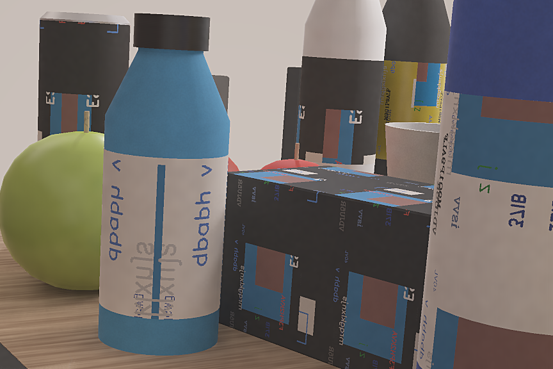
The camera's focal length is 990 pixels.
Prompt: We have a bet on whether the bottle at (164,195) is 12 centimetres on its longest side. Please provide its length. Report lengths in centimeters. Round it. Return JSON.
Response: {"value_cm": 13}

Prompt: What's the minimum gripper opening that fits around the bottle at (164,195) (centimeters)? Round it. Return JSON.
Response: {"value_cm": 5}

